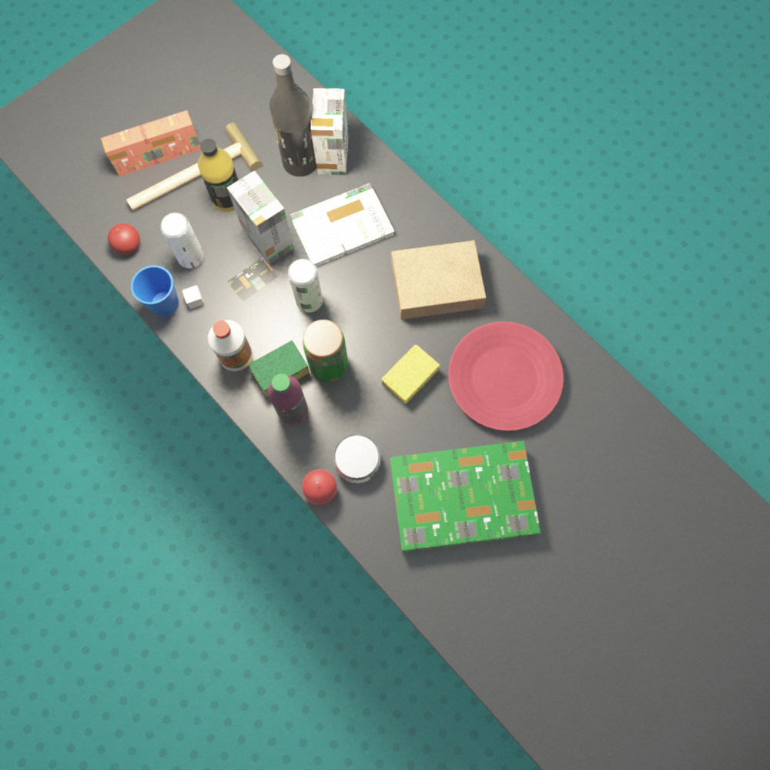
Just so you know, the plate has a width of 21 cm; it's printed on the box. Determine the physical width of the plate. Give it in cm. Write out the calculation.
True size ≈ 21.0 cm (given)
Answer: 21.0 cm
